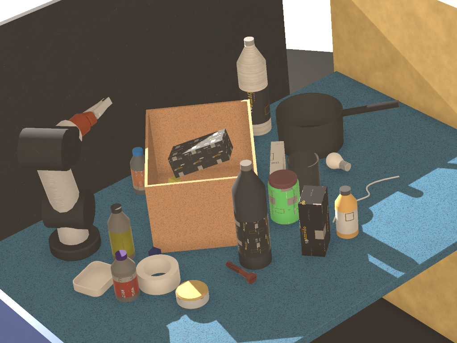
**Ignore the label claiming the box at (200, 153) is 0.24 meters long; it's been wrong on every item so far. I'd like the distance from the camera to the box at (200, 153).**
approximately 3.85 meters

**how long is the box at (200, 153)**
approximately 0.18 meters

